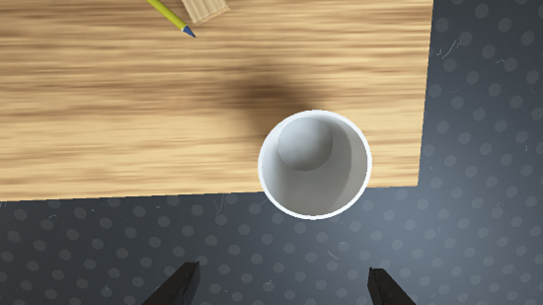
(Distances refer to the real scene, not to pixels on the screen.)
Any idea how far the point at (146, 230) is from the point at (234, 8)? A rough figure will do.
24 centimeters

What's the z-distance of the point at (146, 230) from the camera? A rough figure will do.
34 centimeters

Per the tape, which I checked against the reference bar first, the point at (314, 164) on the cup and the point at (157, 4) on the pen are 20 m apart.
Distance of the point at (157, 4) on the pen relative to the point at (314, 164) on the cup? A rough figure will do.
That 20 m doesn't fit this picture. I'd estimate 20 centimeters.

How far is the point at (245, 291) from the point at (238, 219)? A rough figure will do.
9 centimeters

